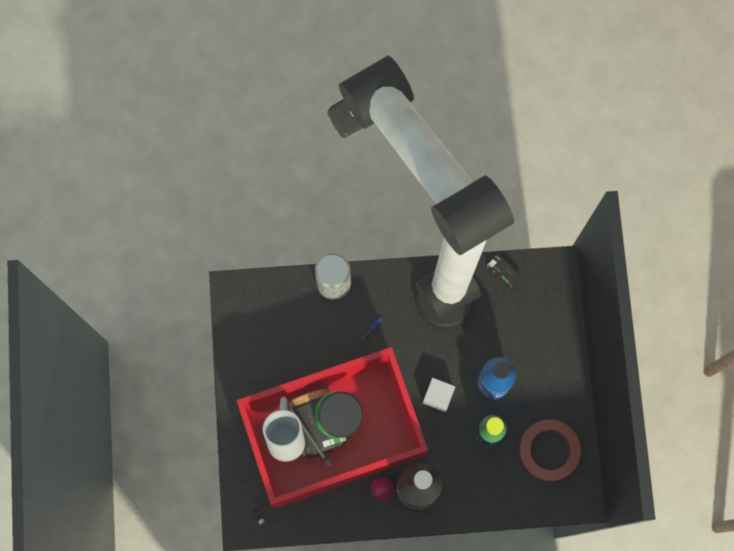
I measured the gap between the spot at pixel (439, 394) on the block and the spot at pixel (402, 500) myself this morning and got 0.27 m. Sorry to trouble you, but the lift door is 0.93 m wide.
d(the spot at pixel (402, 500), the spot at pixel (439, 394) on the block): 0.27 m
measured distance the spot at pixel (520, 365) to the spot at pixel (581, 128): 1.33 m
